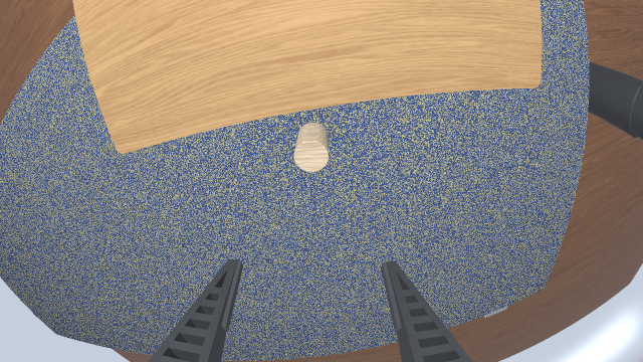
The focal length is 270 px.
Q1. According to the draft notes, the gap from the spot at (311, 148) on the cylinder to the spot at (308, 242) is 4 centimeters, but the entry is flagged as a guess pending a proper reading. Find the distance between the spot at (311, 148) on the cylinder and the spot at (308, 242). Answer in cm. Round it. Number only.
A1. 15

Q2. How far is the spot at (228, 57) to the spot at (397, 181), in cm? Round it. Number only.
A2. 20

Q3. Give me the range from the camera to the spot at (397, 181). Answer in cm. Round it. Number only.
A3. 27

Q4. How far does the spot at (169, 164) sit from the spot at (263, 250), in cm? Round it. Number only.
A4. 15

